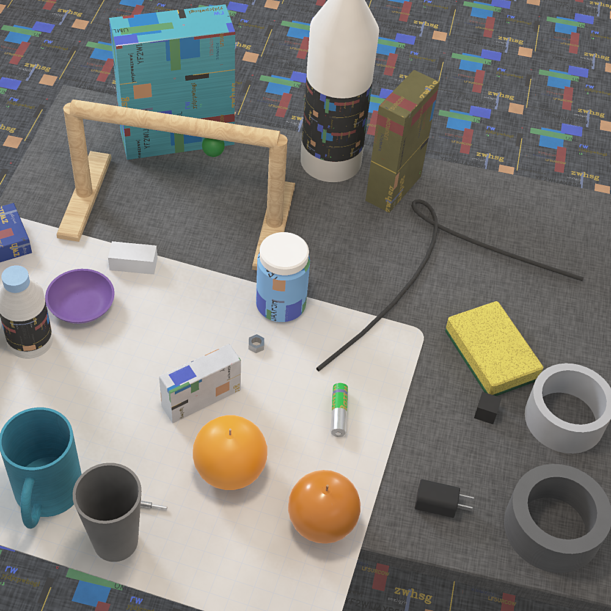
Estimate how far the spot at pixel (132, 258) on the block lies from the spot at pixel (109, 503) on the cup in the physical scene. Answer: 359mm
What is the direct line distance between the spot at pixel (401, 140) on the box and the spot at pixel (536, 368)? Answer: 339mm
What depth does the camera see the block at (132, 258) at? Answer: 1412mm
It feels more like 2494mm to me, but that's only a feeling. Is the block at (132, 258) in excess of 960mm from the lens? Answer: yes
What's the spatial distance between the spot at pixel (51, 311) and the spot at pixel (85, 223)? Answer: 164mm
